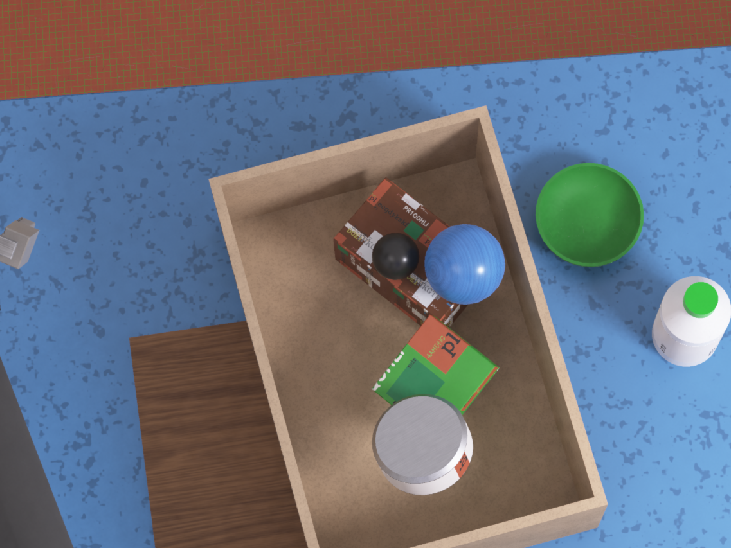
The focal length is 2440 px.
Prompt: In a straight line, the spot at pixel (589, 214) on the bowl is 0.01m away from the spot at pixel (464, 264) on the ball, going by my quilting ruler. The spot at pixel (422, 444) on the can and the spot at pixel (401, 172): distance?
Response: 0.31m.

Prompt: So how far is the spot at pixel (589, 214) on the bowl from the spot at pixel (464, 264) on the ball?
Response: Roughly 0.21m. The 0.01m figure must have the wrong number or unit.

